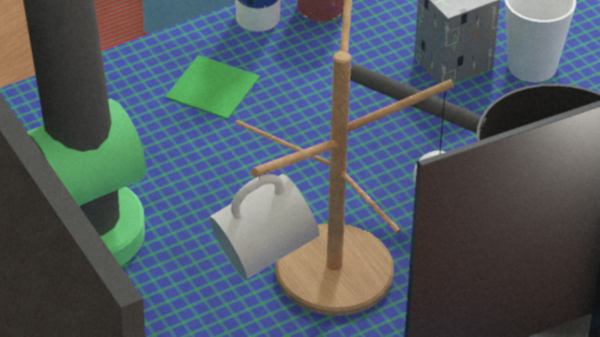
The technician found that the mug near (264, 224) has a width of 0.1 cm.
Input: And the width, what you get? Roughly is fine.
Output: 0.1 cm can't be right. It looks like about 0.1 metres.
